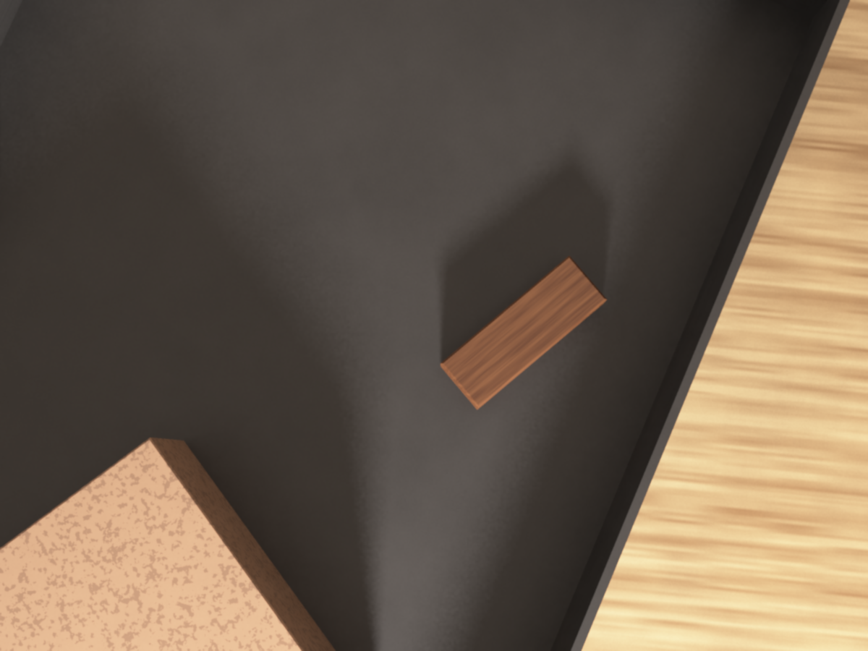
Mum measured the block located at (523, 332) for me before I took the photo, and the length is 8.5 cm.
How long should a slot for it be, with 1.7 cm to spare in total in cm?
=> That would be 10.2 cm.
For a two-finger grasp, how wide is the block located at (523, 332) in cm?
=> The width of the block located at (523, 332) is 3 cm.
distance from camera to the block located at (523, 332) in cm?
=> Measured from the camera, the block located at (523, 332) is 68.3 cm away.
